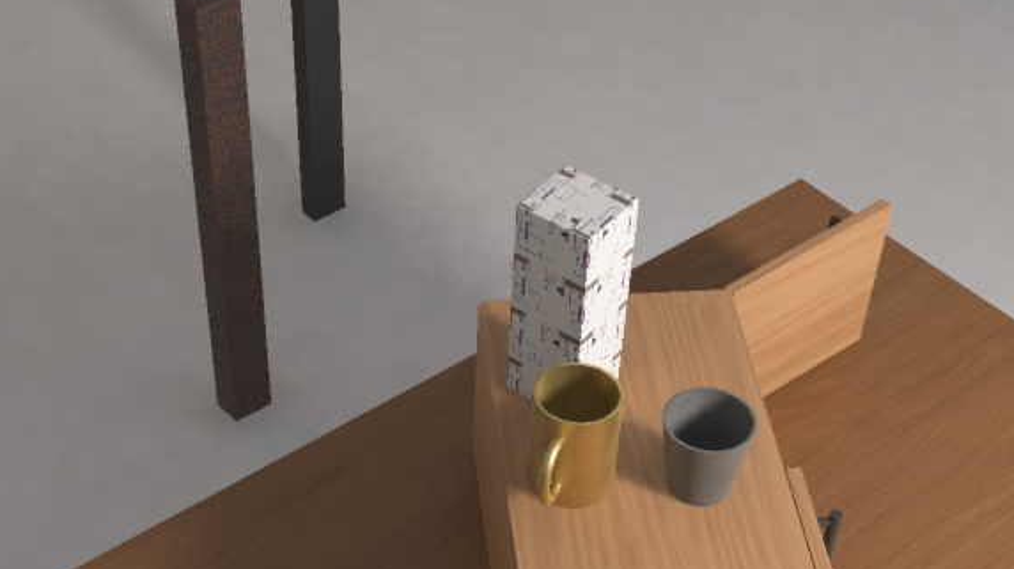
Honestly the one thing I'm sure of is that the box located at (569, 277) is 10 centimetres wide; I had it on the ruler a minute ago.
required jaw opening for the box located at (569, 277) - 10 centimetres
